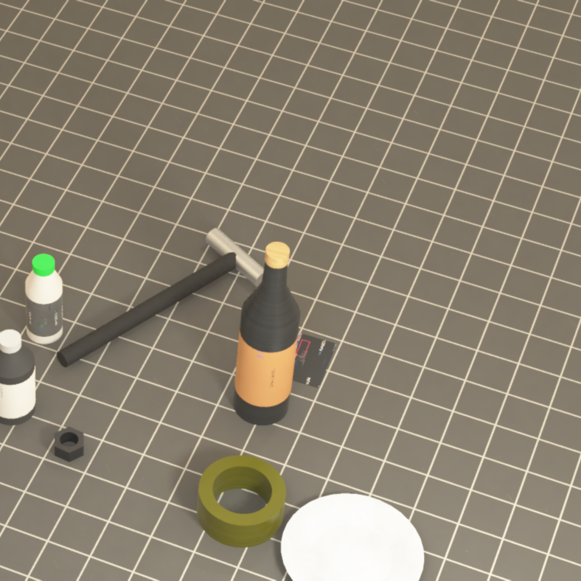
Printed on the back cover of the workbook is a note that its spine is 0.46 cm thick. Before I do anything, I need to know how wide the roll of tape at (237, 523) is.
11 cm.
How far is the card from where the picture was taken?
274 cm.
